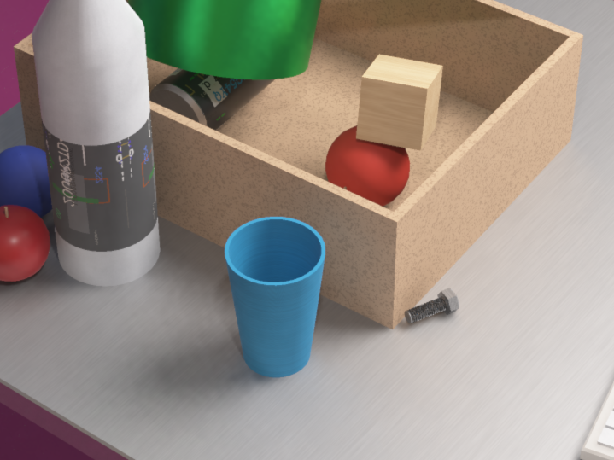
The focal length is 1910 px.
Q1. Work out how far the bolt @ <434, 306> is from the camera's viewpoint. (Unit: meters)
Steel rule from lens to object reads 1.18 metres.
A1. 1.18

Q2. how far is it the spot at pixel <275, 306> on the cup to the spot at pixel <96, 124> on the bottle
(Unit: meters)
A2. 0.15

